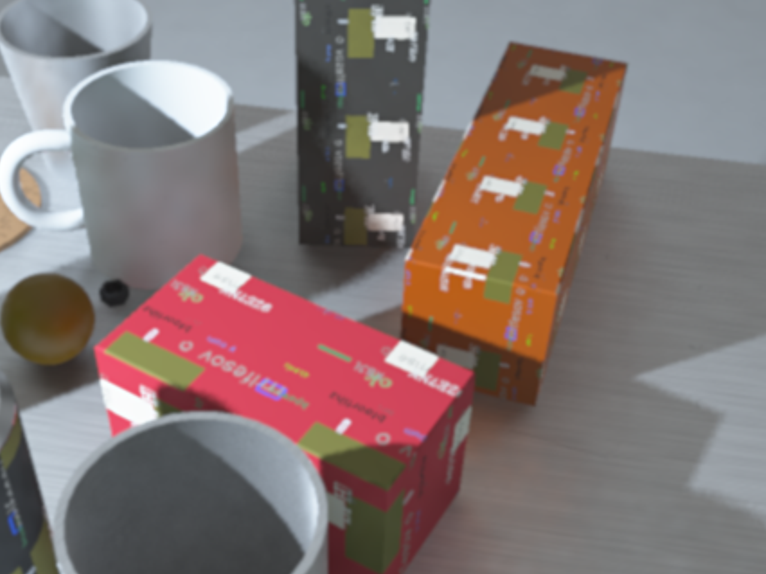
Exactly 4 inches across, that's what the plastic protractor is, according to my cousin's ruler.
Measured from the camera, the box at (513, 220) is 20 inches away.
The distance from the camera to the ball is 20 inches.
